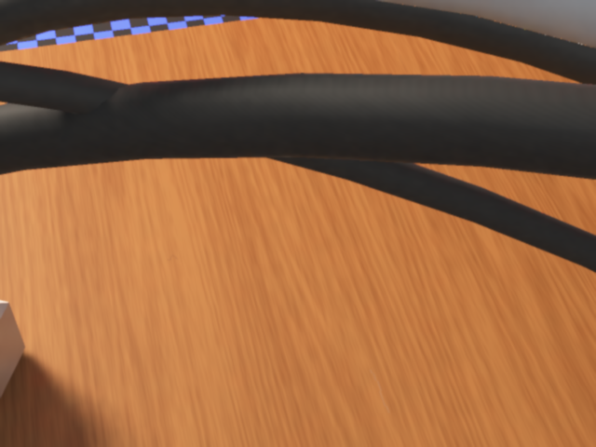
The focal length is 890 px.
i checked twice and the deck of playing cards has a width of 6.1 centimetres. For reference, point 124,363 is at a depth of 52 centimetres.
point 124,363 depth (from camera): 52 centimetres.
